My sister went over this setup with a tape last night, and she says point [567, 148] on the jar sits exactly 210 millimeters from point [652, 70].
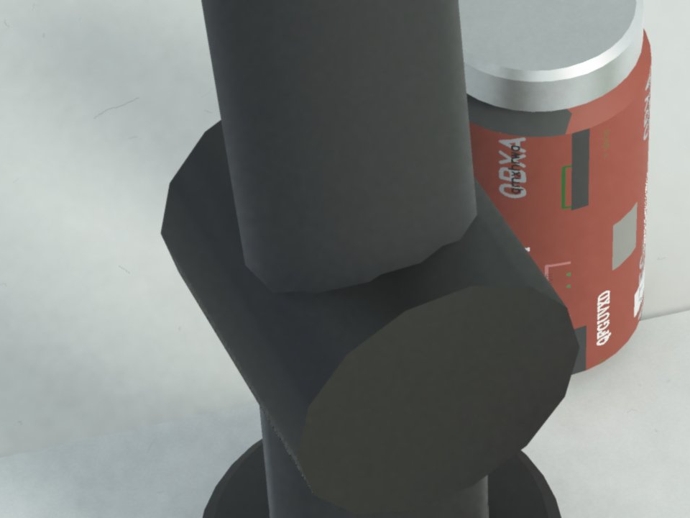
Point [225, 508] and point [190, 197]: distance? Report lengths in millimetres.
142
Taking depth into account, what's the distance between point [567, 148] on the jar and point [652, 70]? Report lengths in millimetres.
210
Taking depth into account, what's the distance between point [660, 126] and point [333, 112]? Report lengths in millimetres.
399
